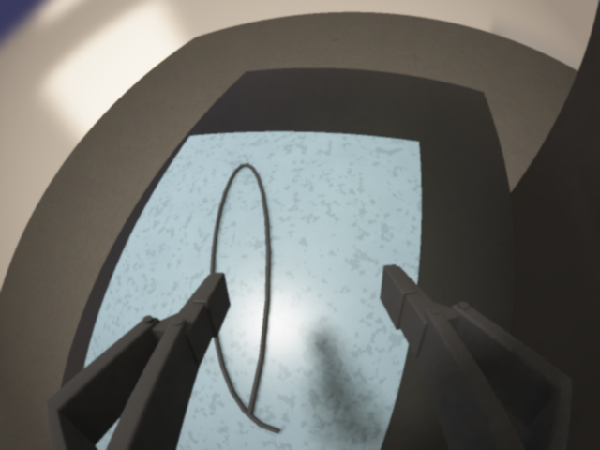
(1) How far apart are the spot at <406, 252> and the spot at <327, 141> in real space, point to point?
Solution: 7.8 inches
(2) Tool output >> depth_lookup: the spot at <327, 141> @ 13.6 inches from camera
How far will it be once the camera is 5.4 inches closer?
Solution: 8.2 inches
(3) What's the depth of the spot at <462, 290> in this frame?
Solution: 8.3 inches
